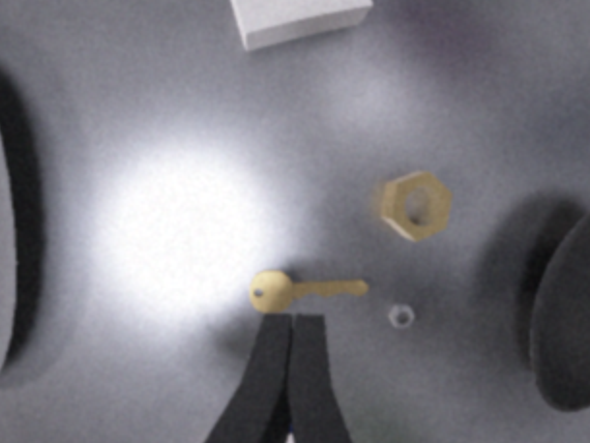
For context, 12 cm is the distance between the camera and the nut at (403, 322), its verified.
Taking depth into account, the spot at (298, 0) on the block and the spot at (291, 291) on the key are 8.6 cm apart.
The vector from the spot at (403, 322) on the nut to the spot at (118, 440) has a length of 11.7 cm.
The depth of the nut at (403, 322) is 12 cm.
